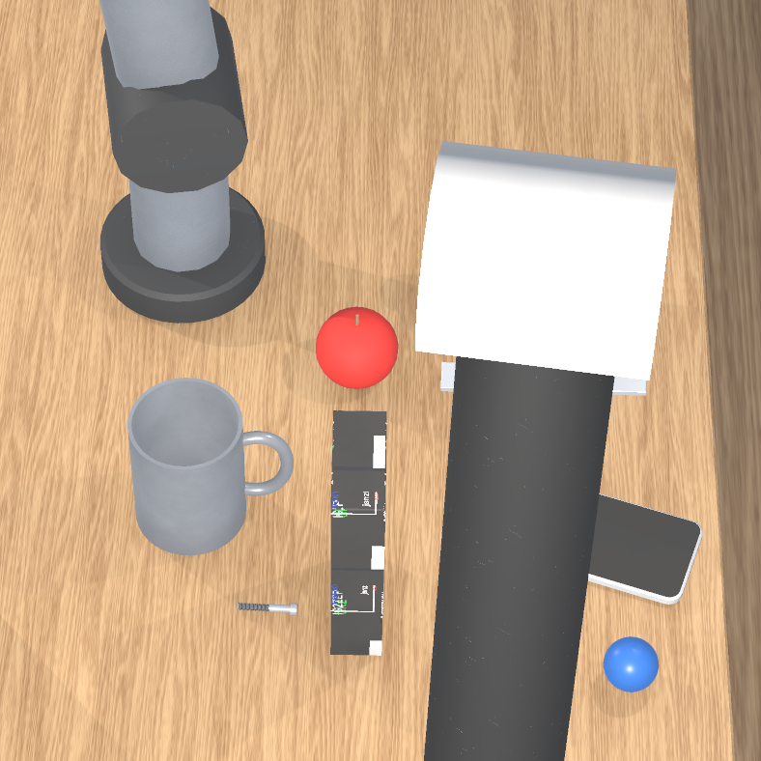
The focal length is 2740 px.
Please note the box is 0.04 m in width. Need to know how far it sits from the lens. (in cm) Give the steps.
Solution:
Real size ≈ 4.0 cm (your figure)
Opposite edges: (331, 532), (385, 533)
Size in pixels = √((385 - 331)² + (533 - 532)²) = 54 px
Depth = focal length × real size / size in pixels = 2740 × 4.0 / 54 = 203.0 cm
